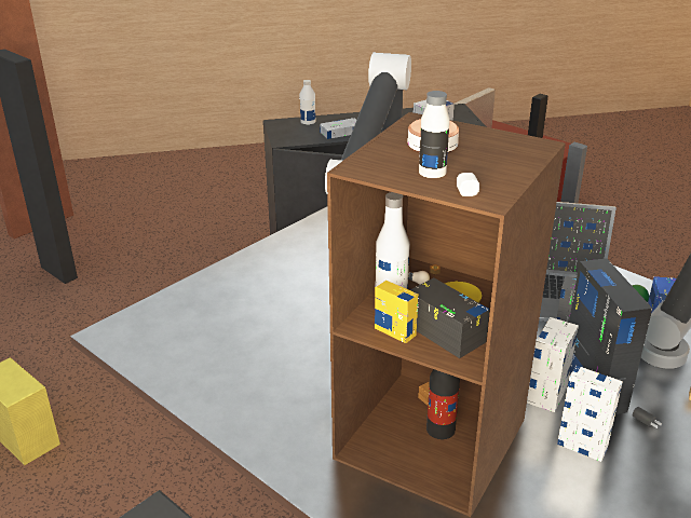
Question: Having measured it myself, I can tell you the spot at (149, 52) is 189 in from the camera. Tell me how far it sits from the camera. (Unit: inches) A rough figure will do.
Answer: 189 in

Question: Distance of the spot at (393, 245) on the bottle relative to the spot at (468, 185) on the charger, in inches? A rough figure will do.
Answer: 10 in

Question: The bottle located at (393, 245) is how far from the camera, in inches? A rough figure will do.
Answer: 55 in

